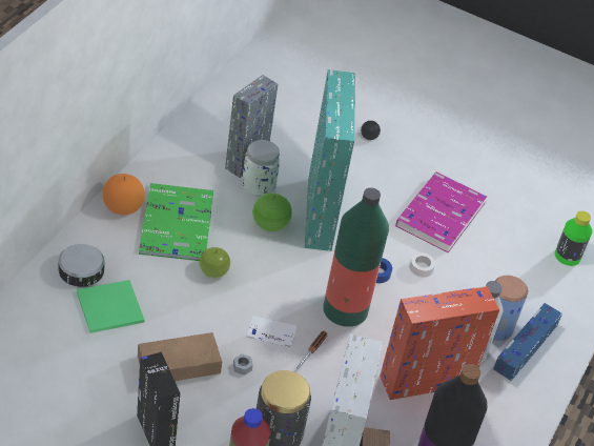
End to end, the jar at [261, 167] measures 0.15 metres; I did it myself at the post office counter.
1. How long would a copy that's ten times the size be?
That would be 1.5 metres.
